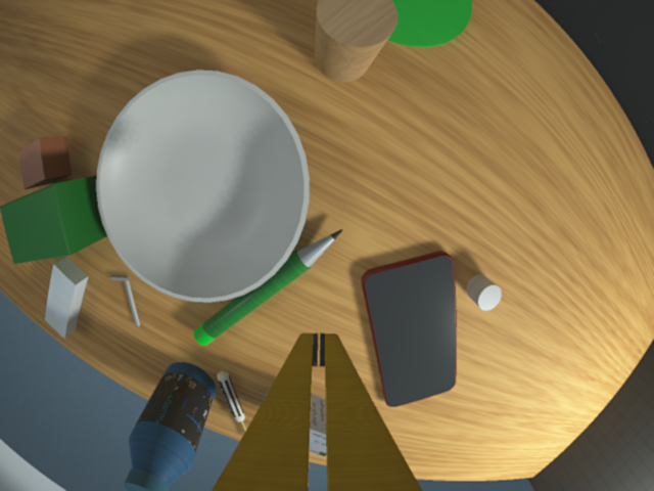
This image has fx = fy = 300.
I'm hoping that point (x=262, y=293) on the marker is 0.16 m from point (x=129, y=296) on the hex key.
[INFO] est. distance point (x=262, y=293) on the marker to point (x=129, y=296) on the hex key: 0.12 m
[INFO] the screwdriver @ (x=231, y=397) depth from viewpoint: 0.23 m
